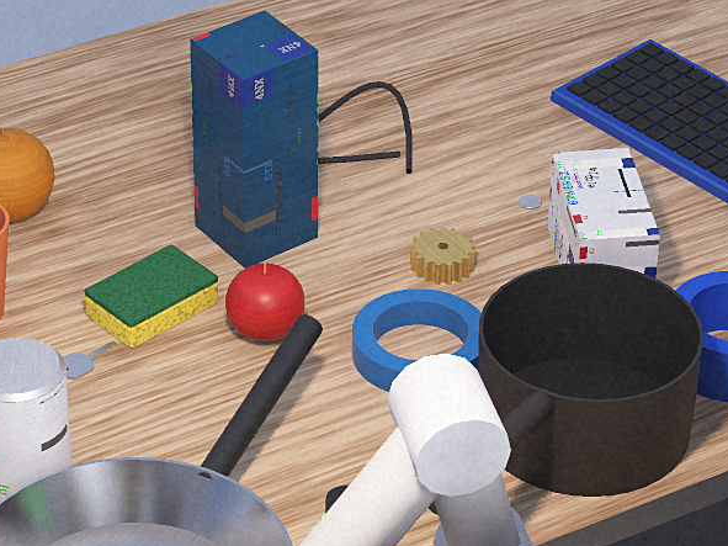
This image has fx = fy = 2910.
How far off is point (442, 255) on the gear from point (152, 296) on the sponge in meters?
About 0.25 meters
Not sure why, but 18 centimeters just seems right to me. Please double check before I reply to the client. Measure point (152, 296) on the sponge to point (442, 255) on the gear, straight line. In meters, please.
About 0.25 meters
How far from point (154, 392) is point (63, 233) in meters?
About 0.23 meters
